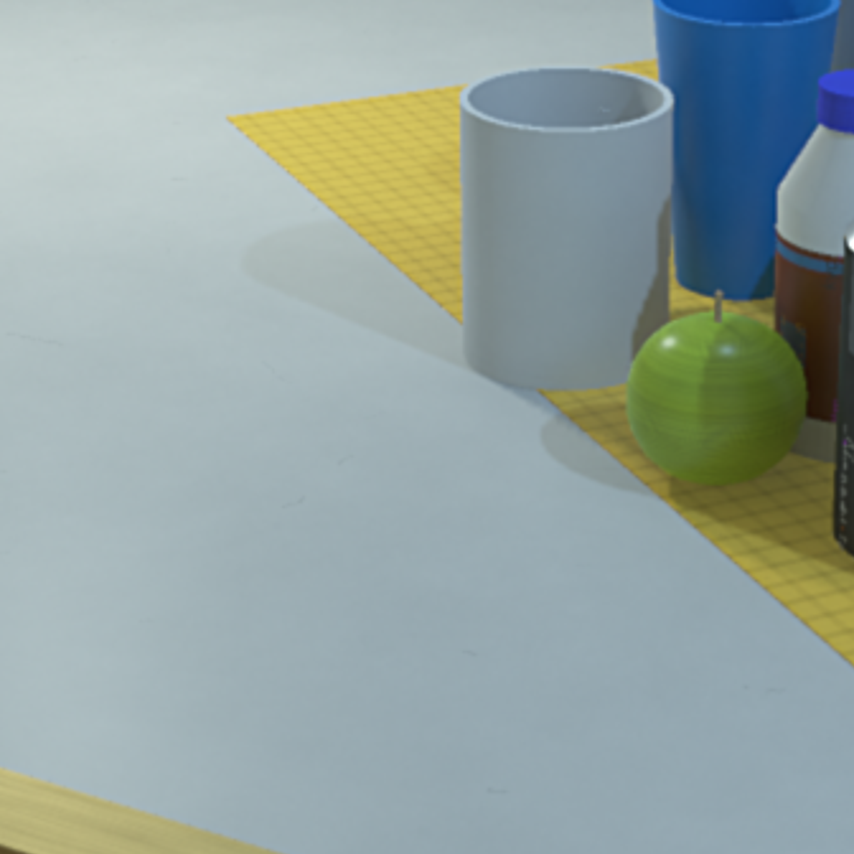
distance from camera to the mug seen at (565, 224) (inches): 39
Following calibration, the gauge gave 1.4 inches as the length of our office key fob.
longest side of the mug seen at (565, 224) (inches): 5
